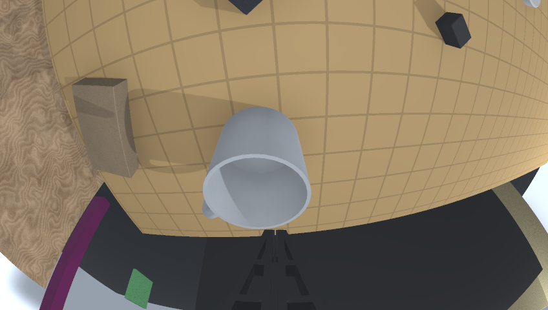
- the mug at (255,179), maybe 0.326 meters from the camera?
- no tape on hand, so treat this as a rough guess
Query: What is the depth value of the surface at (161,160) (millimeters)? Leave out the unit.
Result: 229
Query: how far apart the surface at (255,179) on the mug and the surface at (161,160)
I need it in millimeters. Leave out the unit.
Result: 120
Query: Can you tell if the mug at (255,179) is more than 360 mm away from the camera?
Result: no
